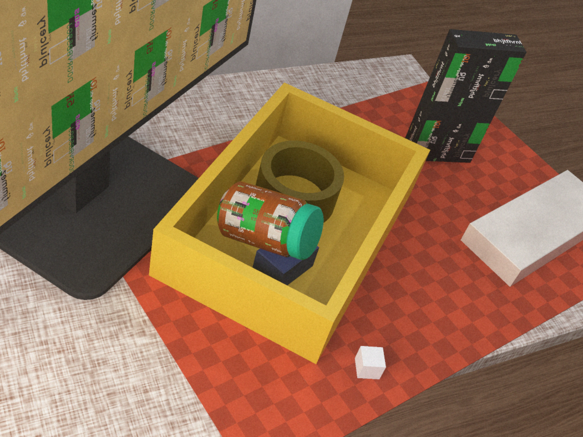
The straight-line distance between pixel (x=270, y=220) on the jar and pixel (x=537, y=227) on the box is 355 mm.
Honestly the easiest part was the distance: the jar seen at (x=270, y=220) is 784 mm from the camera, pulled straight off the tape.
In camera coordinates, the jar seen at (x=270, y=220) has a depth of 784 mm.
